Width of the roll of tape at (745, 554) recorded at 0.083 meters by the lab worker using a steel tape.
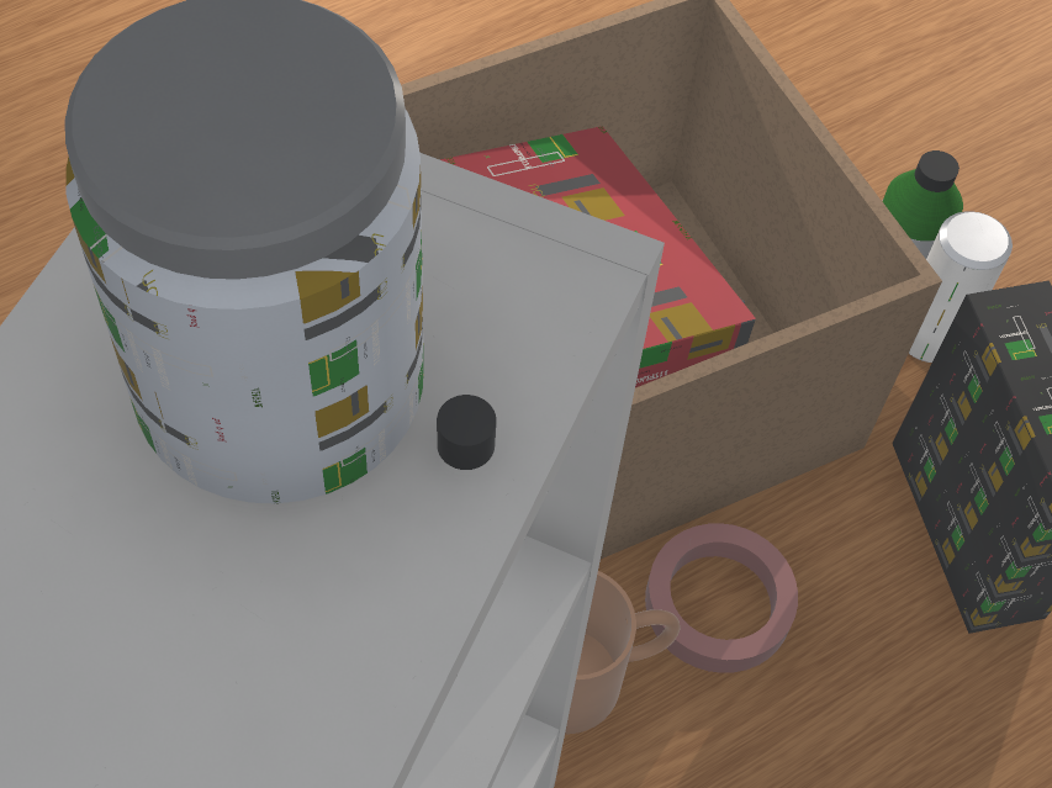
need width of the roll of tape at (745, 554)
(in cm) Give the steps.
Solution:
True size ≈ 8.3 cm (given)
No estimate is needed, so the answer is 8.3 cm.
